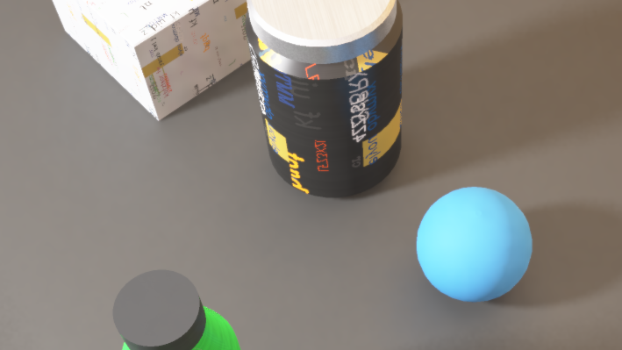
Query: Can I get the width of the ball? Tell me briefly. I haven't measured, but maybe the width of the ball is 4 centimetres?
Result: The ball: about 5.5 centimetres.
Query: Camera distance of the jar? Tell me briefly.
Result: It's about 42.1 centimetres away.
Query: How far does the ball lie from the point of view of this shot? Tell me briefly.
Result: Around 43.4 centimetres.
